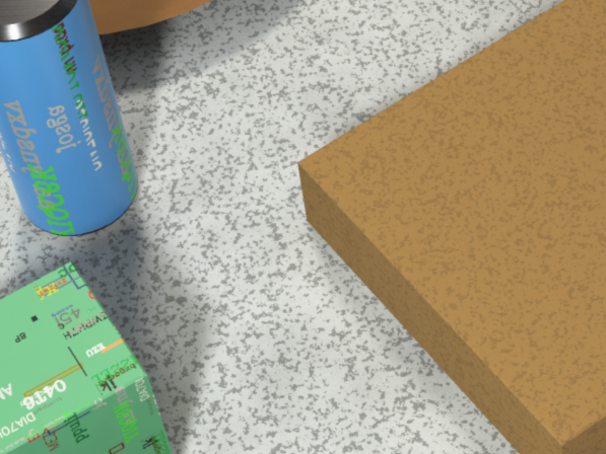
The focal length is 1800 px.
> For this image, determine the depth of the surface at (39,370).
65.1 cm
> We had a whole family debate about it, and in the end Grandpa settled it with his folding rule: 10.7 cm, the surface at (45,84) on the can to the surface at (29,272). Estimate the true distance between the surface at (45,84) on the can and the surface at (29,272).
10.7 cm
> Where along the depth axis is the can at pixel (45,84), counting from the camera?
69.8 cm
